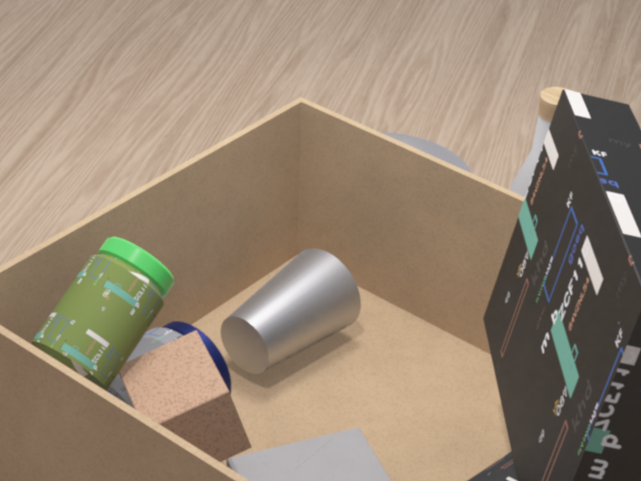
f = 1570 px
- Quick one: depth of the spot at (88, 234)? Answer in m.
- 1.23 metres
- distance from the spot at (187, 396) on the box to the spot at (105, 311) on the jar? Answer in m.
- 0.084 metres
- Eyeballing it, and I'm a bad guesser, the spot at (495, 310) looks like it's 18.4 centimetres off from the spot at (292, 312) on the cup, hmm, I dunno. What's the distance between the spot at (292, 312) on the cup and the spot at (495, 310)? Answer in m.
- 0.195 metres
